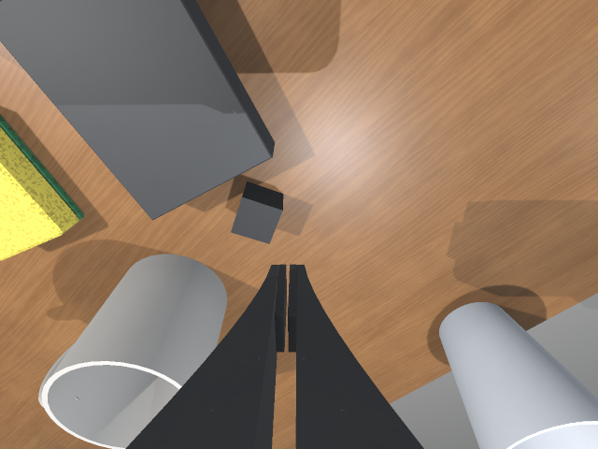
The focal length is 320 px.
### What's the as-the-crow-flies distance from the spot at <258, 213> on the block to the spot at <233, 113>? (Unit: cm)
7cm

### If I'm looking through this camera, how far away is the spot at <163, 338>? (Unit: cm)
19cm

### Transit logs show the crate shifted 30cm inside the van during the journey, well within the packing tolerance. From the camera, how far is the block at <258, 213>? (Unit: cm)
21cm

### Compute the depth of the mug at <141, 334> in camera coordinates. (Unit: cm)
18cm

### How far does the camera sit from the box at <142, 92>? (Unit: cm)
16cm

